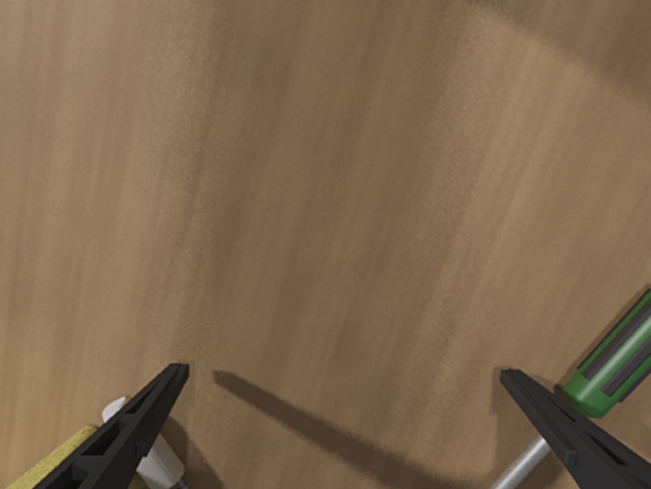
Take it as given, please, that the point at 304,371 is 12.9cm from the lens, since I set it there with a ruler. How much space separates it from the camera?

12.9cm

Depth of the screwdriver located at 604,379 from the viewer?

Around 11.8cm

